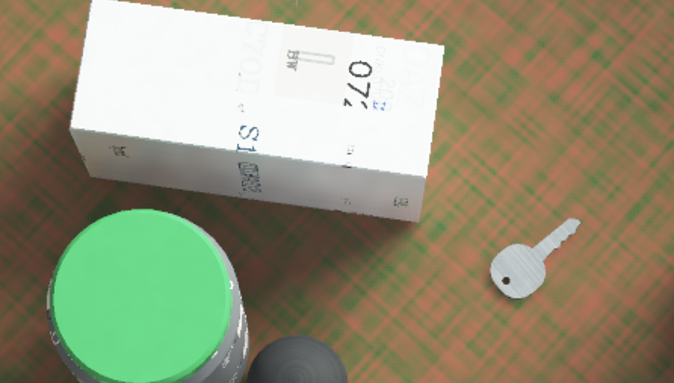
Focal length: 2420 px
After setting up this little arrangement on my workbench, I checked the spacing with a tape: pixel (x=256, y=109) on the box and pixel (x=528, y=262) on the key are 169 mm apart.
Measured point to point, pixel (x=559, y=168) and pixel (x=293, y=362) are 172 mm apart.
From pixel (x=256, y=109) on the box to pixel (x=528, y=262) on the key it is 169 mm.
